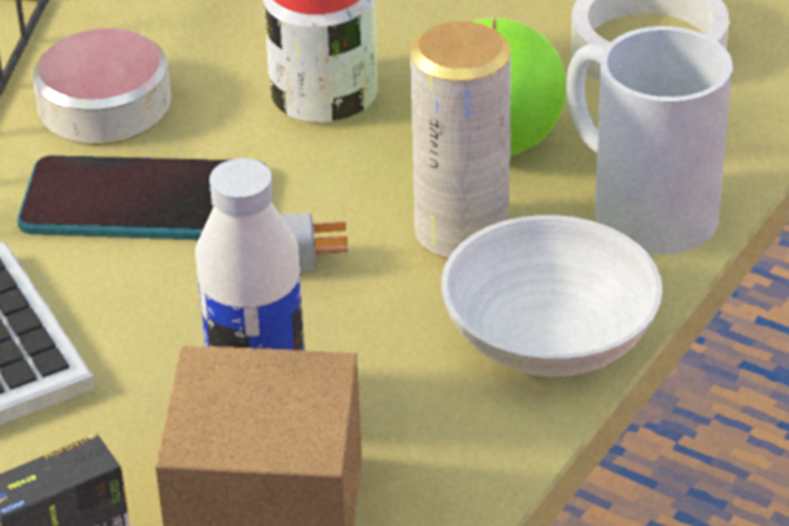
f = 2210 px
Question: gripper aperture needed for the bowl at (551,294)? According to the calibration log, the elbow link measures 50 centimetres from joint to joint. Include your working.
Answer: Depth ≈ 118.1 cm
Edges: (443, 295), (660, 295)
Size in the image = 660 - 443 = 217 px
Actual size = depth * size in the image / focal length = 118.1 * 217 / 2210 = 11.6 cm
